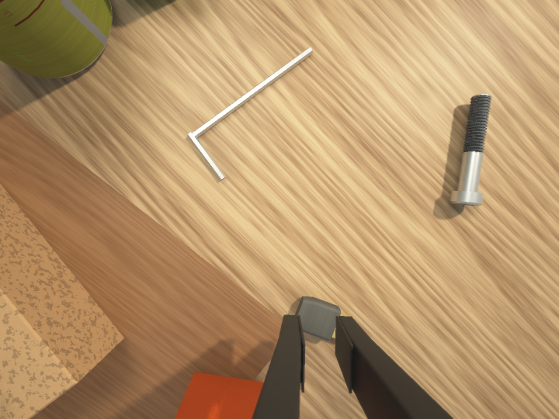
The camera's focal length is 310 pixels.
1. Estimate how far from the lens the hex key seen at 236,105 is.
6.6 inches
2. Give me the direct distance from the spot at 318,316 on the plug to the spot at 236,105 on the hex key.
4.9 inches
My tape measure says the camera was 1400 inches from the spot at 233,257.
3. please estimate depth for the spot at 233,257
I think there's been a mix-up: it looks like 6.8 inches, not 1400 inches.
